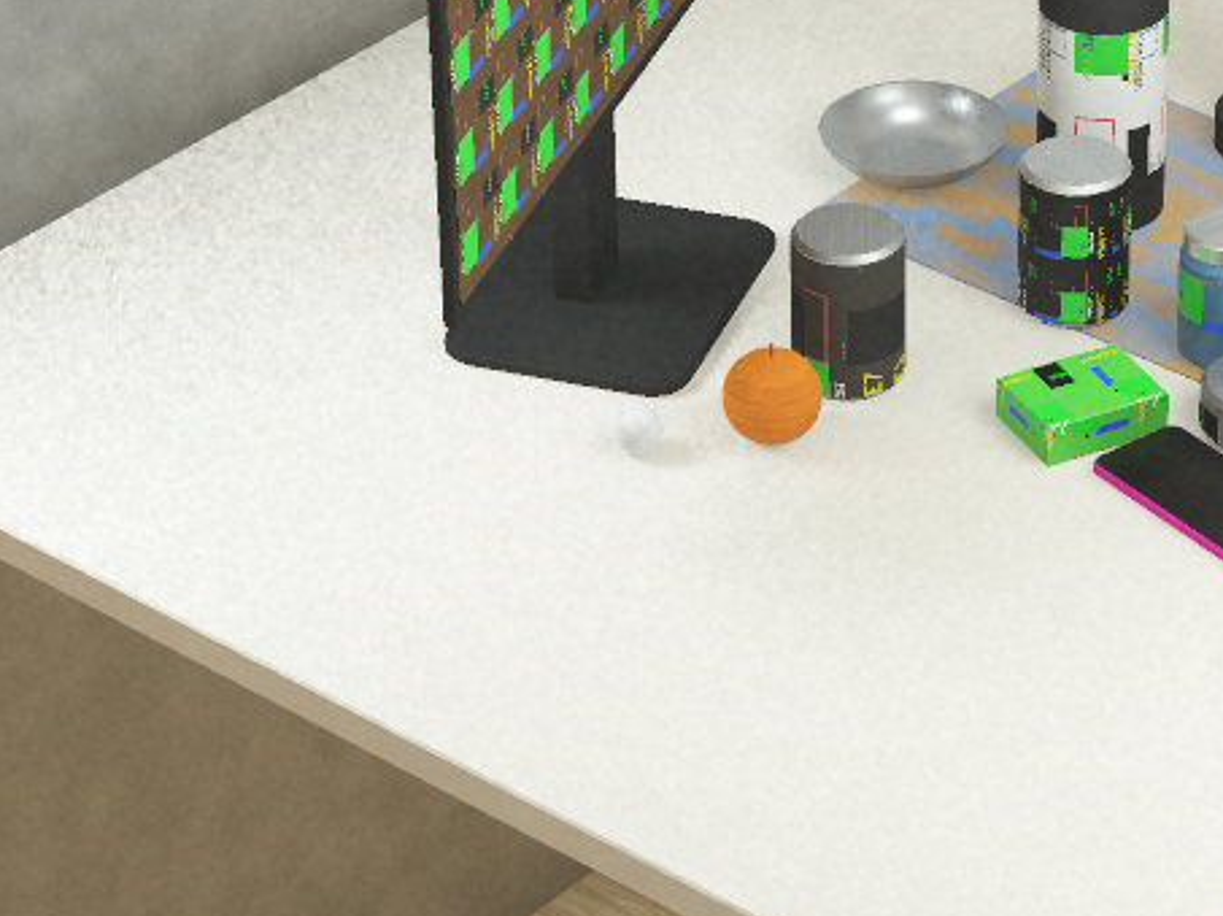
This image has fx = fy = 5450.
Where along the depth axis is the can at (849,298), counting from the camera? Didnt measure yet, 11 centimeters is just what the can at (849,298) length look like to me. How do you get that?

Real size ≈ 12.6 cm
Edge pixels: (847, 204), (847, 398)
Size in the image = 398 - 204 = 194 px
Depth = focal length × real size / size in the image = 5450 × 12.6 / 194 = 354.0 cm
